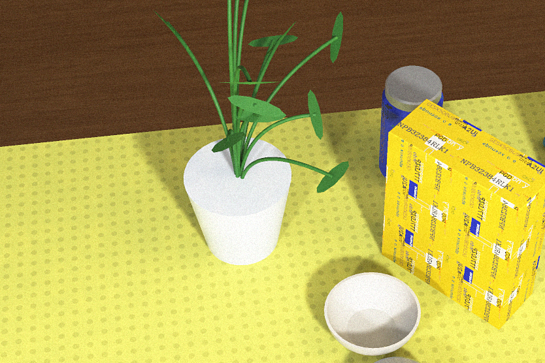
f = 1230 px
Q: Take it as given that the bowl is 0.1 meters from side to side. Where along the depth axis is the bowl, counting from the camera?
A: 1.3 meters
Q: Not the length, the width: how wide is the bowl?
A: 0.1 meters
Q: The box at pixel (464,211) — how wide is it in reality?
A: 0.2 meters
